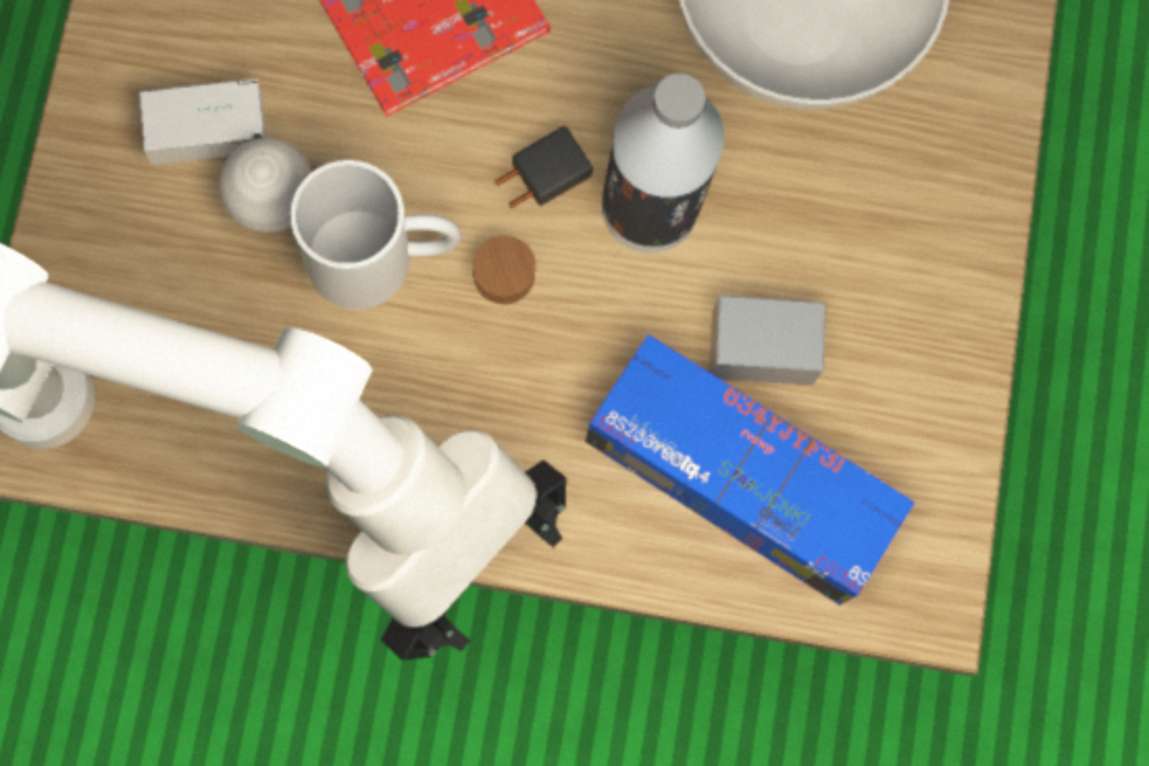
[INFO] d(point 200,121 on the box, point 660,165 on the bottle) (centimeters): 34.1
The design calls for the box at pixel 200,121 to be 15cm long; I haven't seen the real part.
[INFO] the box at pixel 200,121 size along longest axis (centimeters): 8.5
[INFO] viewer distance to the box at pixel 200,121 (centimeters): 132.3
